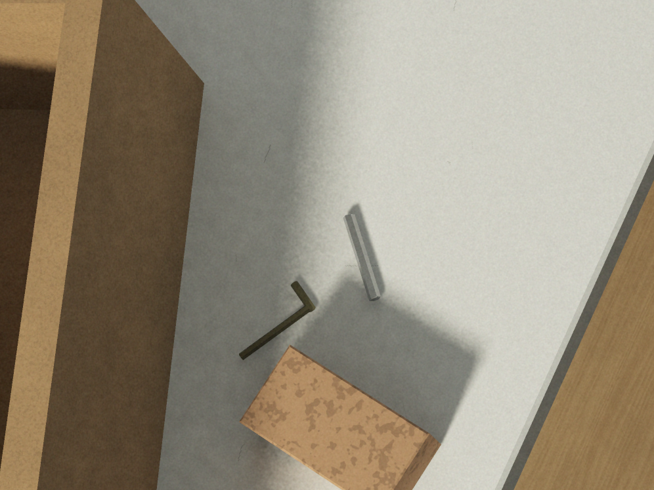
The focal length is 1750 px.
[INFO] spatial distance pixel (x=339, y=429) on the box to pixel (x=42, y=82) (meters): 0.189
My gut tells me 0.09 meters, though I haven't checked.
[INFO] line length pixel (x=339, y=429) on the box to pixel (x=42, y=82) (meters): 0.189
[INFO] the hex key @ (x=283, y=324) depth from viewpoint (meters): 0.697
